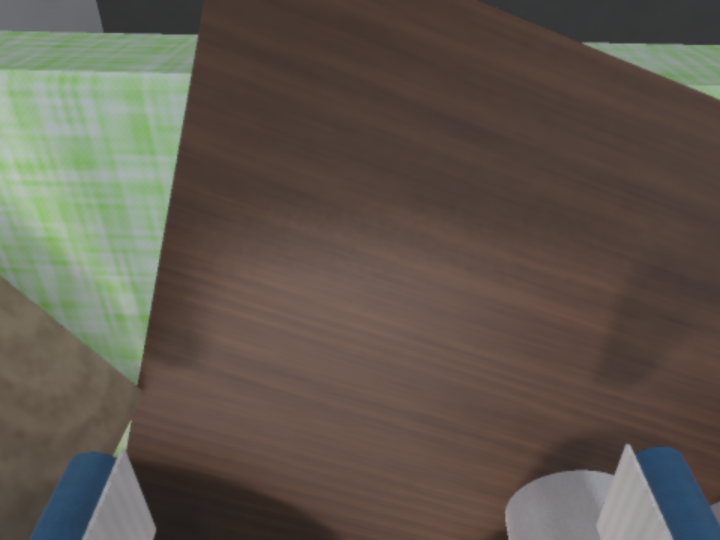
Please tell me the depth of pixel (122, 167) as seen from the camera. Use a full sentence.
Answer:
The z-distance from the camera to pixel (122, 167) is 0.094 m.
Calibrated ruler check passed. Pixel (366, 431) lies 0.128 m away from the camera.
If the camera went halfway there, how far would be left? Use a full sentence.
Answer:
Going by the figure you gave, it's 0.064 m.
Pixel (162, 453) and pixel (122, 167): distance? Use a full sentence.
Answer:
The distance from pixel (162, 453) to pixel (122, 167) is 0.073 m.
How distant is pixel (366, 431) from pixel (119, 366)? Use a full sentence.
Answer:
The segment joining pixel (119, 366) and pixel (366, 431) has a length of 0.055 m.
